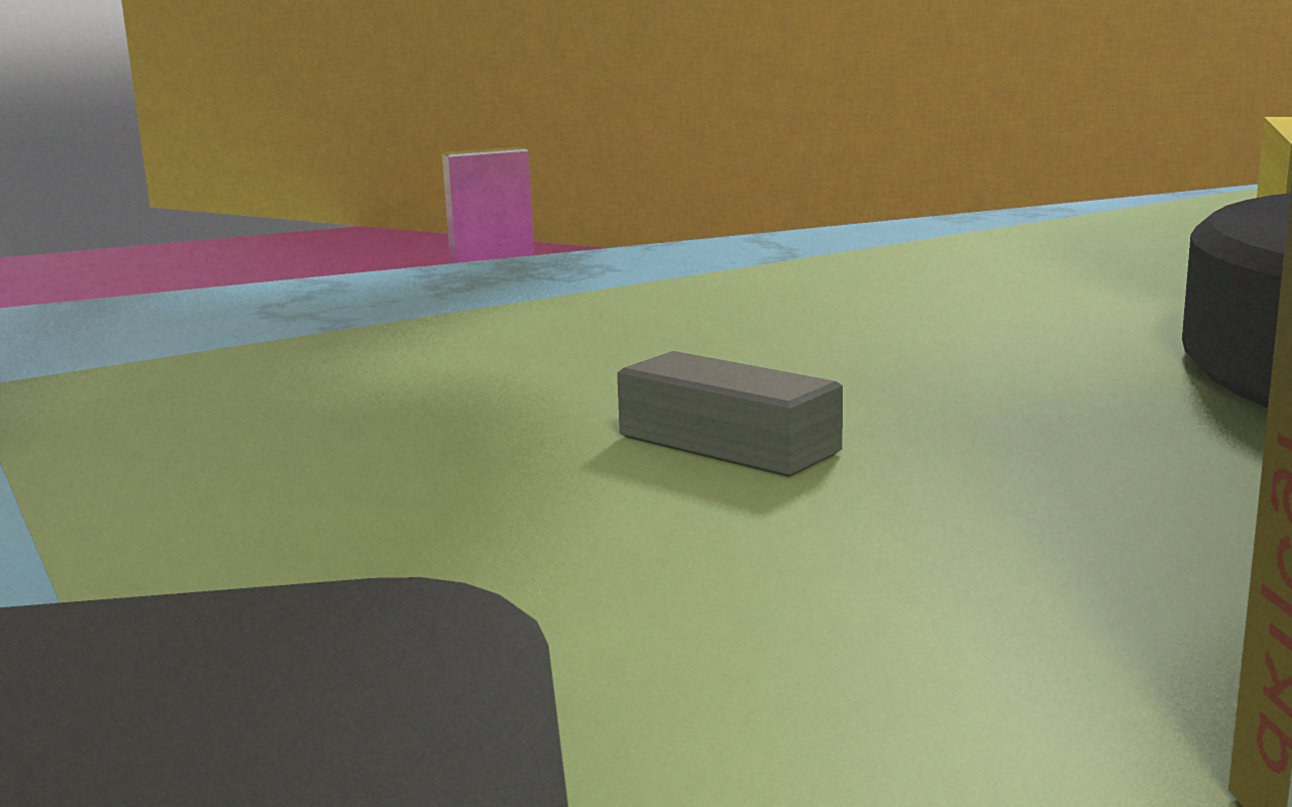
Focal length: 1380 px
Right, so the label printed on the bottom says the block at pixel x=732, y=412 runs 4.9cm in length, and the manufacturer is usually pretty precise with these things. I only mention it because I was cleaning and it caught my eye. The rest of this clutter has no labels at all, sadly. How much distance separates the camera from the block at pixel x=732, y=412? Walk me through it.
Actual size = 4.9 cm (as stated)
Endpoints: (618, 392), (841, 434)
Apparent size = sqrt((841 - 618)**2 + (434 - 392)**2) = 227 px
Depth = focal length * actual size / apparent size = 1380 * 4.9 / 227 = 29.8 cm
